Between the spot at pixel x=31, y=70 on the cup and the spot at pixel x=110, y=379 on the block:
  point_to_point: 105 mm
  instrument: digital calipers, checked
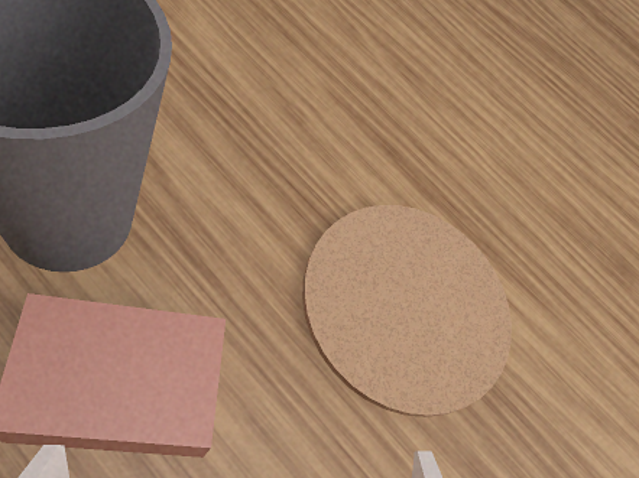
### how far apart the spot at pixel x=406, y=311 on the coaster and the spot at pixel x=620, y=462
112 mm

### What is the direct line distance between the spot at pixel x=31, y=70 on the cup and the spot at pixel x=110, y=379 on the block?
105 mm

